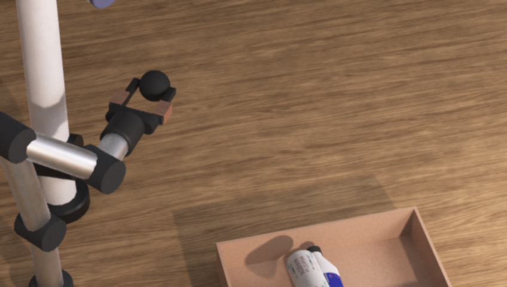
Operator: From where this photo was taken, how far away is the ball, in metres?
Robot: About 2.26 m.
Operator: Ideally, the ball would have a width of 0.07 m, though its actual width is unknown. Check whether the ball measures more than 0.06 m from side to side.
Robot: Nope.
